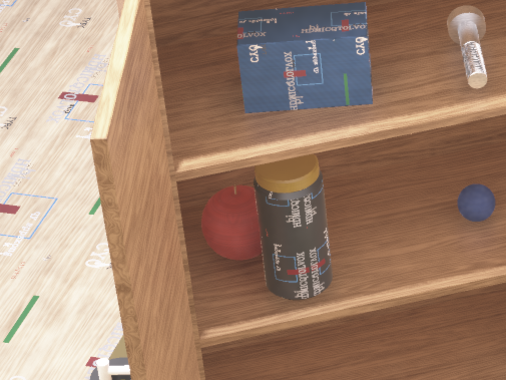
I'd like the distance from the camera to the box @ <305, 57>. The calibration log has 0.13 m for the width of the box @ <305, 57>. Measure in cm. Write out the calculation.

Real span ≈ 13.0 cm, as given
Opposite edges: (239, 62), (369, 53)
Span in the image = √((369 − 239)² + (62 − 53)²) = 130 px
Focal length ≈ 2310 px
Distance = focal length × real span / span in the image = 2310 × 13.0 / 130 = 231.0 cm
